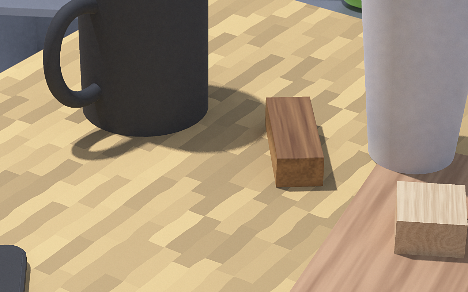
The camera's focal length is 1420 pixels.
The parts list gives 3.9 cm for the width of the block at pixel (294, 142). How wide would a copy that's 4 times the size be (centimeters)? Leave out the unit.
15.6
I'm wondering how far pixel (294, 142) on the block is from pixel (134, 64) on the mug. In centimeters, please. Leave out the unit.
13.7
